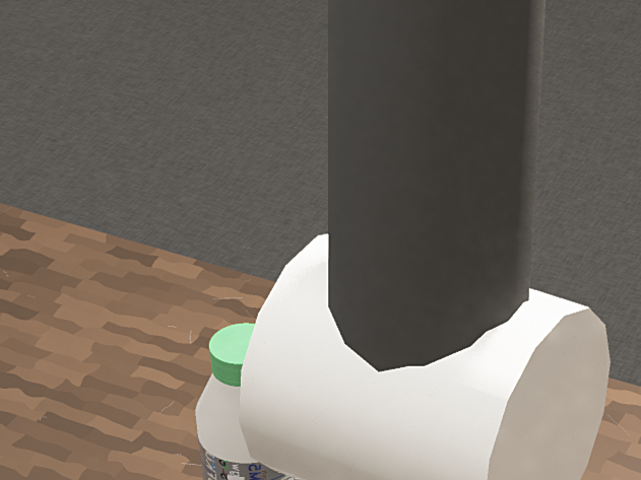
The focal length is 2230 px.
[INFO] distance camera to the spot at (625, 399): 114.2 cm.
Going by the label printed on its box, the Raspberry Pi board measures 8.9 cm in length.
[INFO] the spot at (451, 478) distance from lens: 87.6 cm.
